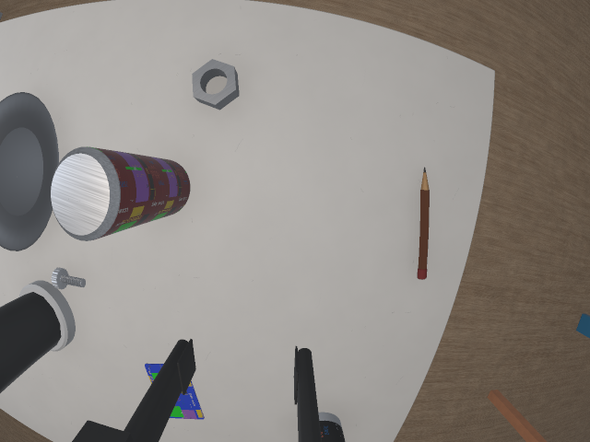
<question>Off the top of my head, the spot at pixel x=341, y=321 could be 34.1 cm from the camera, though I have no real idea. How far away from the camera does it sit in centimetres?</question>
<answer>About 29.1 cm.</answer>
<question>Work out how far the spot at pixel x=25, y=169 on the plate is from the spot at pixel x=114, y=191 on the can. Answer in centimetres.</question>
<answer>About 25.7 cm.</answer>
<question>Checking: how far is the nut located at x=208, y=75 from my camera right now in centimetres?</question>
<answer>About 24.5 cm.</answer>
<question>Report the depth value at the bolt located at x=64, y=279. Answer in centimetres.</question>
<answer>About 26 cm.</answer>
